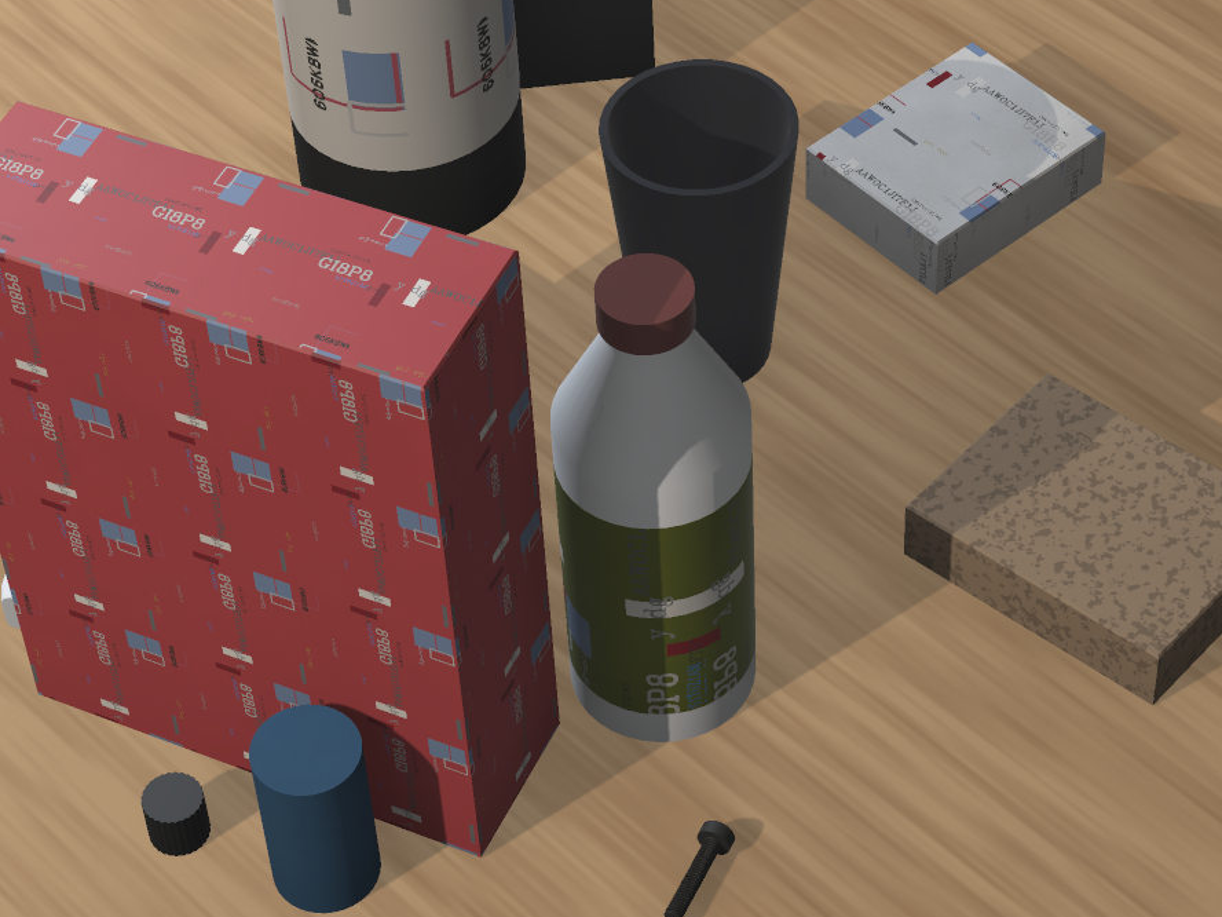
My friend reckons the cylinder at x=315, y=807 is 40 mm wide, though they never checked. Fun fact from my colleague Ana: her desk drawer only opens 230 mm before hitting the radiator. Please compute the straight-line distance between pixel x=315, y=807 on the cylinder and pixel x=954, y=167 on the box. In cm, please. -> 37.7
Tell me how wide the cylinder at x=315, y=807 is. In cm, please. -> 3.4
